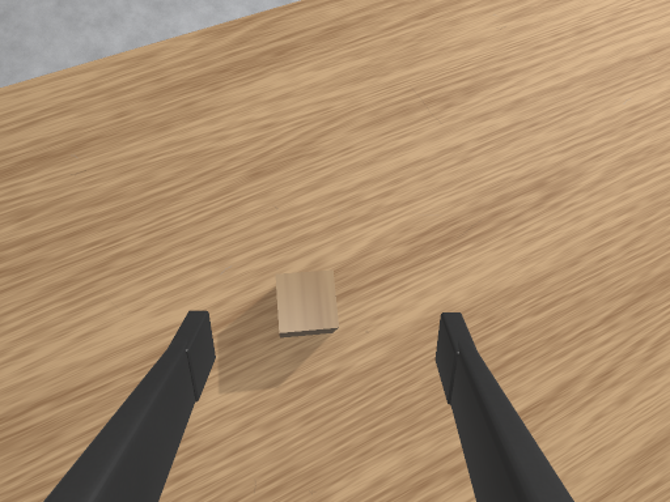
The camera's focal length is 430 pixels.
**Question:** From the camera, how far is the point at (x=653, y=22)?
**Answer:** 33.6 cm.

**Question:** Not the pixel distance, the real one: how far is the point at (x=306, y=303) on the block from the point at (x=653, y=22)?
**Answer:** 35.1 cm.

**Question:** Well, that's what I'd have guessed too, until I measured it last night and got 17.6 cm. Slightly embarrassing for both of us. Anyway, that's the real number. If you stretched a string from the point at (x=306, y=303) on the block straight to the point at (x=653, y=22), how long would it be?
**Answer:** 17.6 cm.

